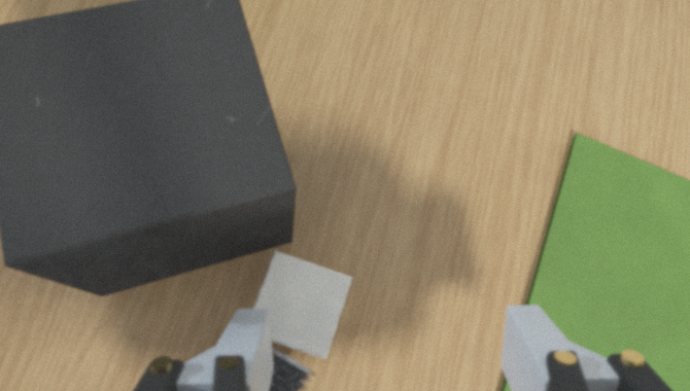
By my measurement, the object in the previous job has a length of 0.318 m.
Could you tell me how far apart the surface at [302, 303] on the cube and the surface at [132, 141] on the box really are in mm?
68 millimetres
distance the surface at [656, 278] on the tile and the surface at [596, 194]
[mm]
38 millimetres
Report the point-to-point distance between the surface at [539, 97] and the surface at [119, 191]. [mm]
168 millimetres
